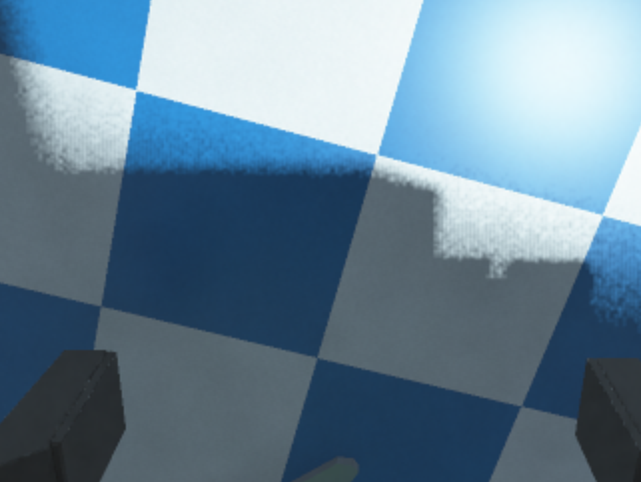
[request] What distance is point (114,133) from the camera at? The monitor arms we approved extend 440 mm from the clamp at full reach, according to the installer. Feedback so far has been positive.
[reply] About 146 mm
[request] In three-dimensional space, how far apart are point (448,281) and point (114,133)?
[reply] About 77 mm
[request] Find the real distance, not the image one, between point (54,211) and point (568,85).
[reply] About 110 mm
